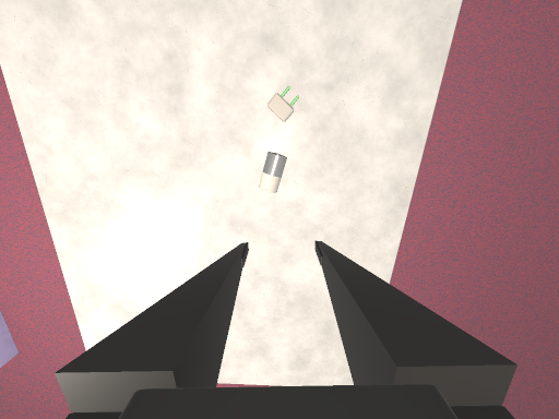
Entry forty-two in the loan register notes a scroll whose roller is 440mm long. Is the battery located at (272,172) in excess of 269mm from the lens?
Yes
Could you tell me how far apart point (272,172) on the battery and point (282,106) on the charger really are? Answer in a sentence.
The vector from point (272,172) on the battery to point (282,106) on the charger has a length of 101mm.
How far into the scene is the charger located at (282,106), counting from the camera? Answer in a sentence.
The depth of the charger located at (282,106) is 324mm.
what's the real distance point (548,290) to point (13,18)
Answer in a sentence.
The vector from point (548,290) to point (13,18) has a length of 2342mm.
